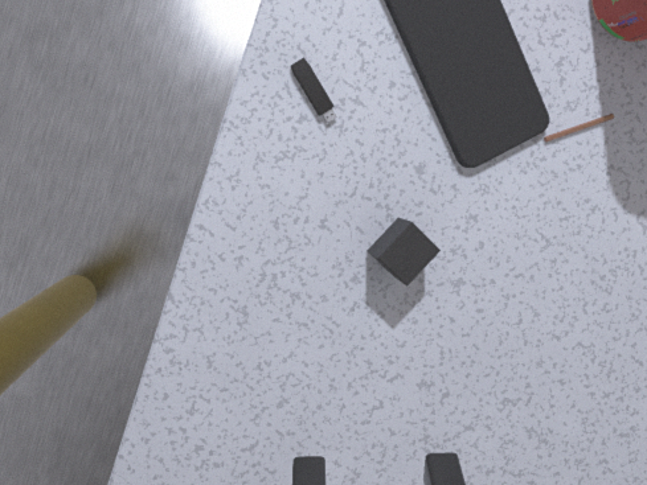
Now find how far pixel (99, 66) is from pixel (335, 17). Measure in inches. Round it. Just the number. 37
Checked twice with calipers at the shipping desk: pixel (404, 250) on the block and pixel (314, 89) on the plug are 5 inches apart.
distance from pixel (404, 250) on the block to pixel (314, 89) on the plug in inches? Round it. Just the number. 5
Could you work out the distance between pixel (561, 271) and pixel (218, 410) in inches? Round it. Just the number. 11
